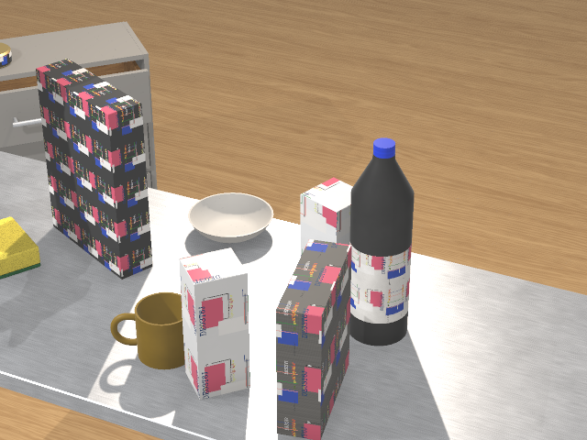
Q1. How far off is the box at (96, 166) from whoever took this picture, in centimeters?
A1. 203 cm

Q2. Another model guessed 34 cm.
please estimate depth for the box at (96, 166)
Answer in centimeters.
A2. 203 cm

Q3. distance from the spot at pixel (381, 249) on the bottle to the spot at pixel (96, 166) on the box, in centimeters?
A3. 47 cm

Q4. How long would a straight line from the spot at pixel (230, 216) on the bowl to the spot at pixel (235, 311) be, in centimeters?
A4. 48 cm

